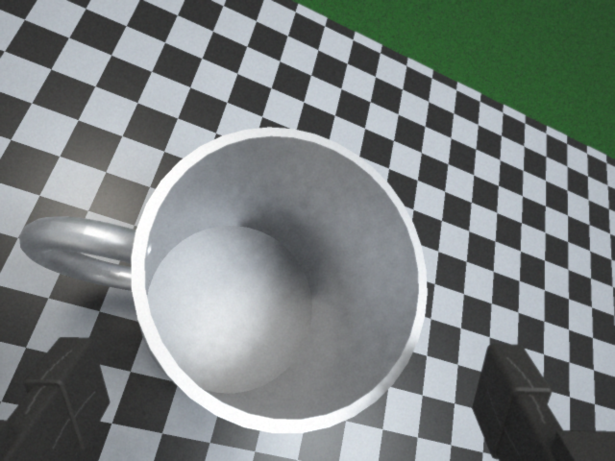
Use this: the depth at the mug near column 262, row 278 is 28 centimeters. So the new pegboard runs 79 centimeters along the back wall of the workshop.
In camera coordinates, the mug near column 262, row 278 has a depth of 28 centimeters.
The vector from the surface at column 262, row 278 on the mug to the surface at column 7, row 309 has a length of 14.5 centimeters.
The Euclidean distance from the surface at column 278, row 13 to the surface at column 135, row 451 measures 33.7 centimeters.
